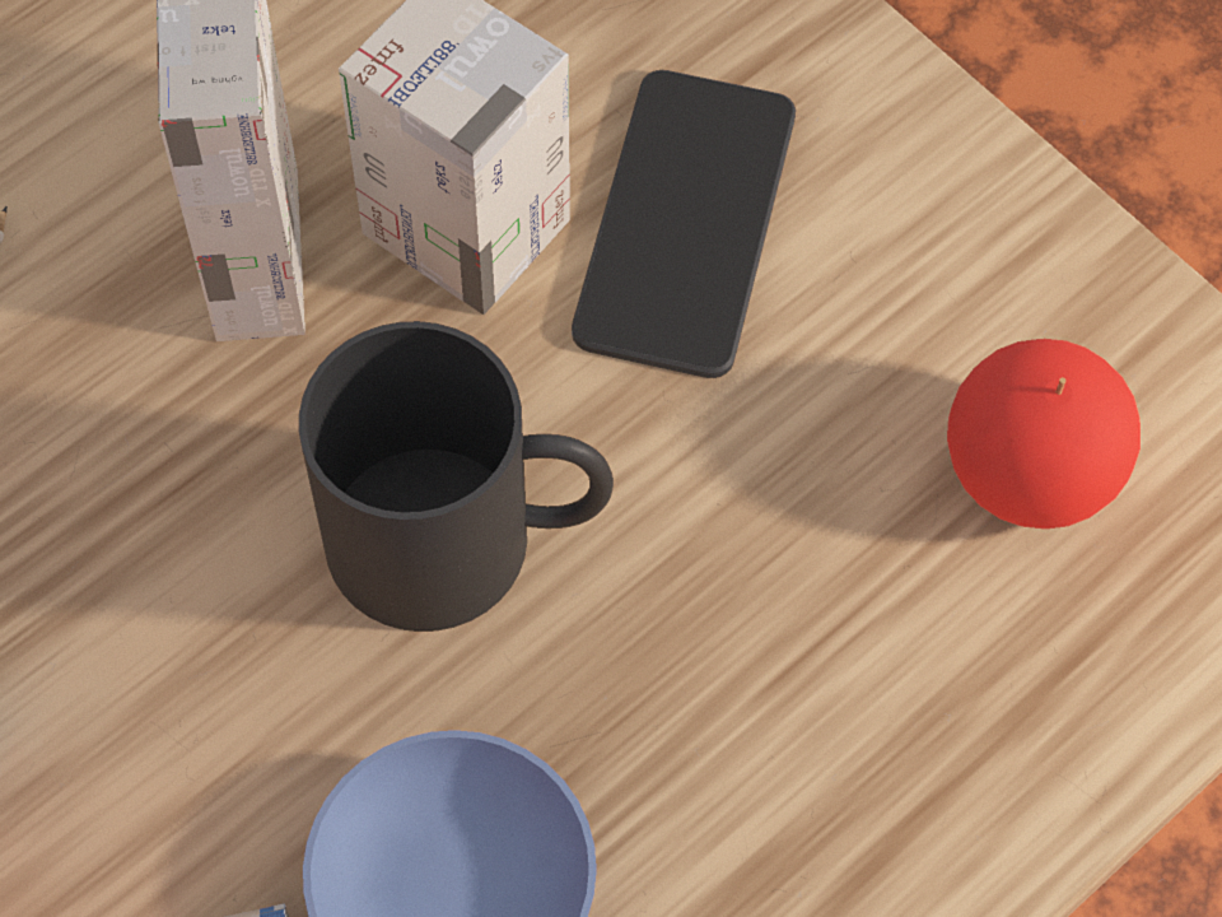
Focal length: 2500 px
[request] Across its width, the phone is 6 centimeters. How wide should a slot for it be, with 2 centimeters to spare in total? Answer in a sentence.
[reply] That would be 8 centimeters.
